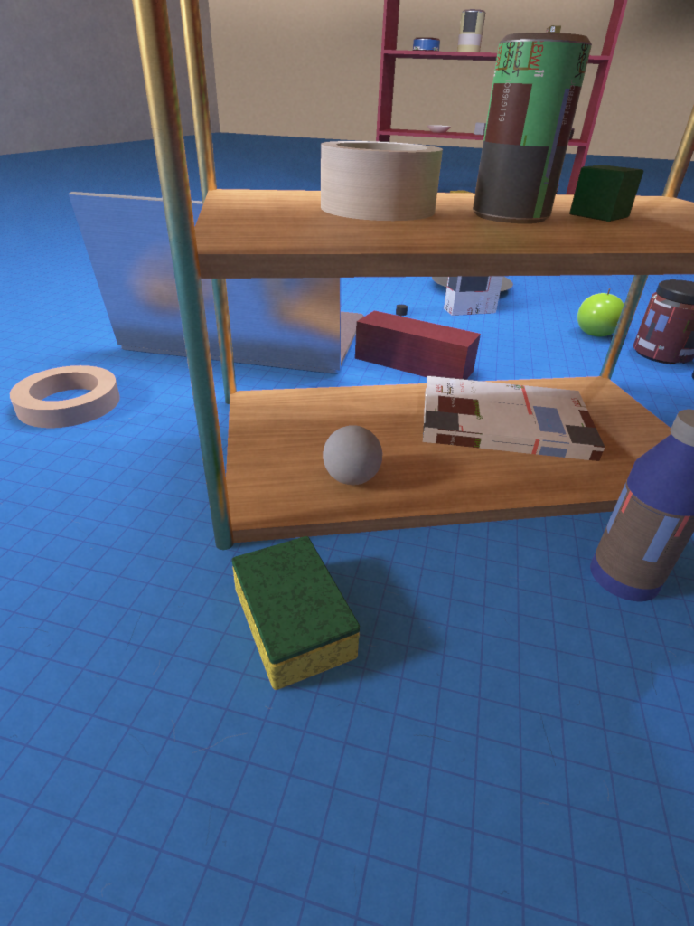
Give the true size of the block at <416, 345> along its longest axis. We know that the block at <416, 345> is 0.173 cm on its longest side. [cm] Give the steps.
0.173 cm can't be right, so I'll go by the picture.
Distance from the camera ≈ 73.5 cm
Edges: (356, 334), (474, 360)
Size in the image = √((474 − 356)² + (360 − 334)²) = 121 px
Focal length ≈ 520 px
True size = distance from the camera × size in the image / focal length = 73.5 × 121 / 520 = 17.1 cm
